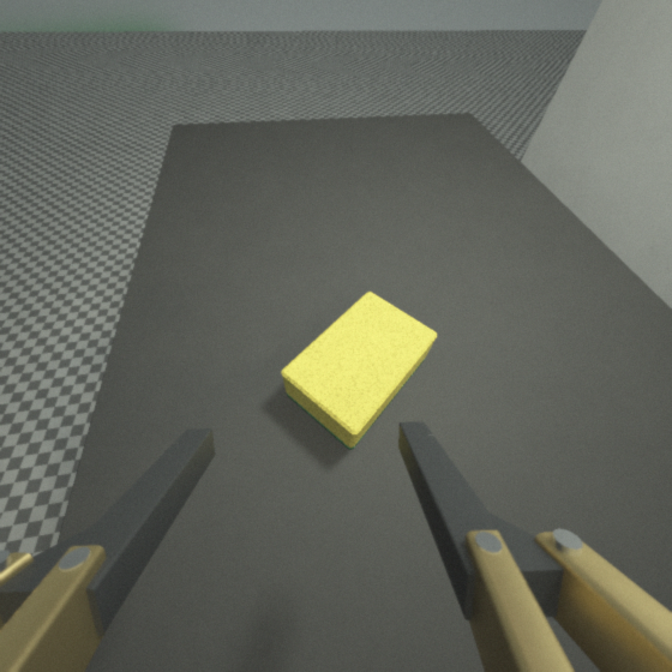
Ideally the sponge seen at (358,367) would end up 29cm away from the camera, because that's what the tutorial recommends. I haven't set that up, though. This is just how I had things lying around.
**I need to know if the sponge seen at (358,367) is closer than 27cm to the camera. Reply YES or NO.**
YES

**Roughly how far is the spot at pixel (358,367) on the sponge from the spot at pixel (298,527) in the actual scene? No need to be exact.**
11cm

